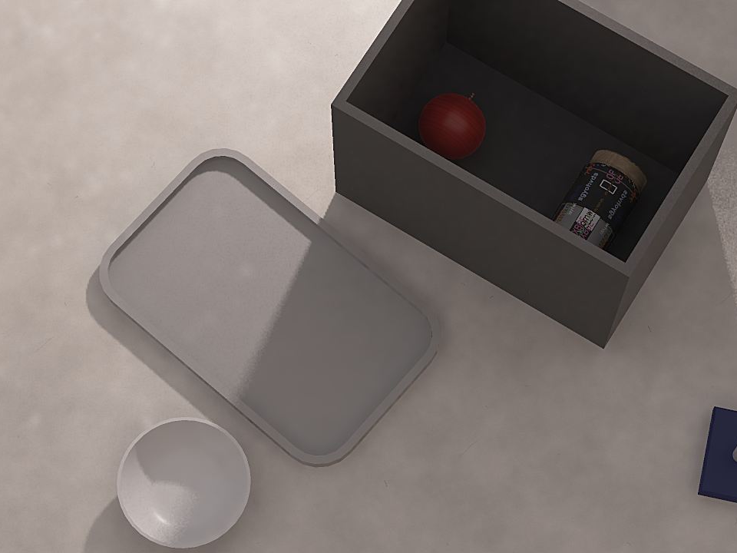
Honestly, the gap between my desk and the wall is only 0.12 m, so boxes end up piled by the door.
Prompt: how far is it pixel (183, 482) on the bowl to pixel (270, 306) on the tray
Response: Approximately 0.19 m.

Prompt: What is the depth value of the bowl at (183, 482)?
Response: Approximately 2 m.

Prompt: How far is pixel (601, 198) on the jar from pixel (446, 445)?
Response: Approximately 0.27 m.

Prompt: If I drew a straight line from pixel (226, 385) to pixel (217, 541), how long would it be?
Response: Approximately 0.15 m.

